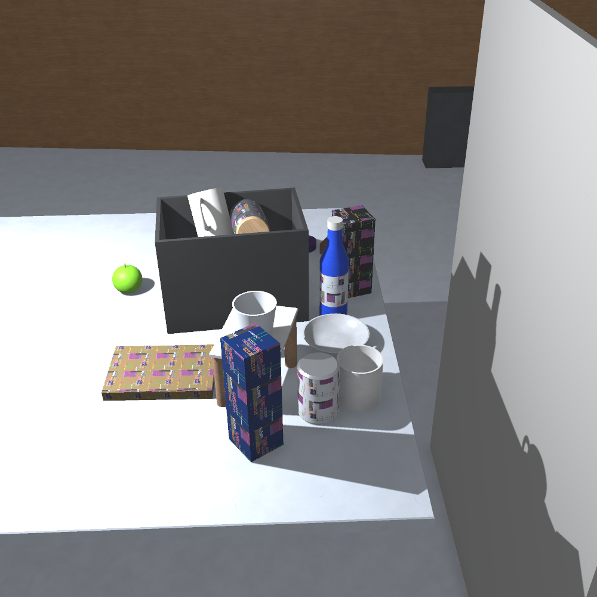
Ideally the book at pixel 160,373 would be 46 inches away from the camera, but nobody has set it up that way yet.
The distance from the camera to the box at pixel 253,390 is 45.1 inches.
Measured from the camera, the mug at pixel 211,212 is 59.9 inches away.
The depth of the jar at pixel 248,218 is 57.3 inches.
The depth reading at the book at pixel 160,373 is 54.7 inches.
